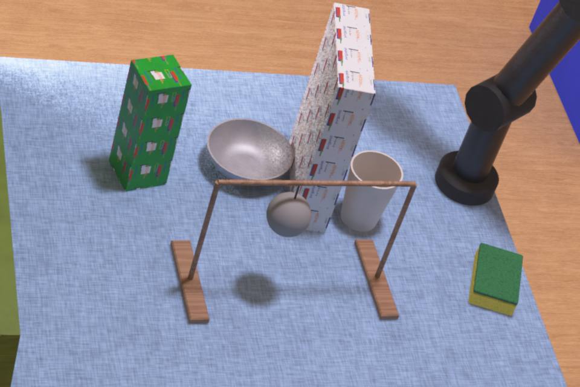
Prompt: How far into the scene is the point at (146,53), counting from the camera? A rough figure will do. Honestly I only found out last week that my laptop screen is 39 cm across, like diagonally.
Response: 406 cm

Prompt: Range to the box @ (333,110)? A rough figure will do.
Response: 243 cm

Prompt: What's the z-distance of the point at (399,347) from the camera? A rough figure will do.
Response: 247 cm

